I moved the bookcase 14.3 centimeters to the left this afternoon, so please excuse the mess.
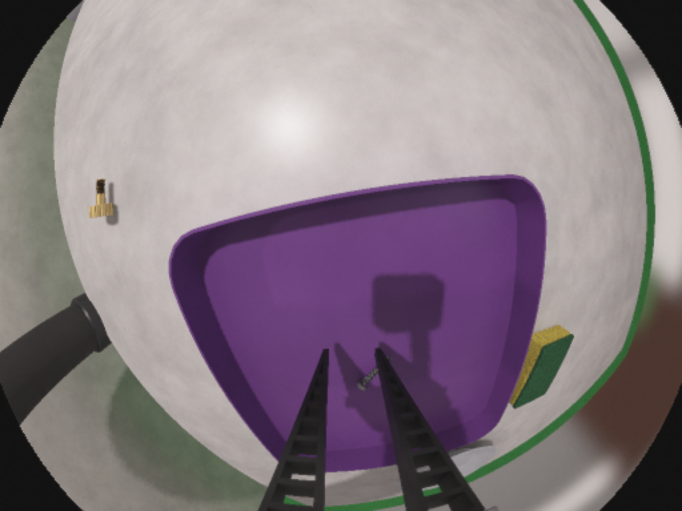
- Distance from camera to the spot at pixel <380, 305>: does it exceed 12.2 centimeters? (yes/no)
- Yes.
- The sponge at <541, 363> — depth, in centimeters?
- ~15.5 centimeters.
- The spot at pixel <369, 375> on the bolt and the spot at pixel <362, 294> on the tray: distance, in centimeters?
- ~7.5 centimeters.
